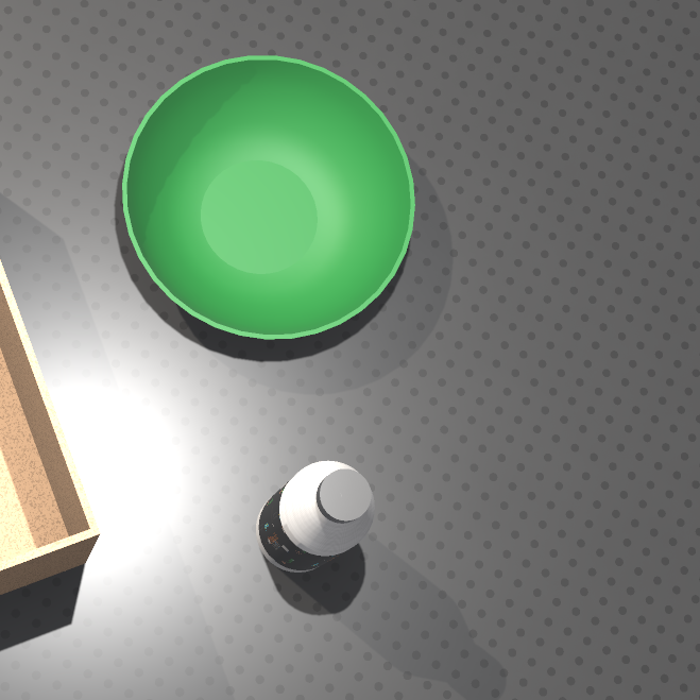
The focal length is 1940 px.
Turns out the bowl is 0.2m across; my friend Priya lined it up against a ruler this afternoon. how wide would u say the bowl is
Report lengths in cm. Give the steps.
Real span ≈ 20.0 cm (given)
So the width is 20.0 cm.
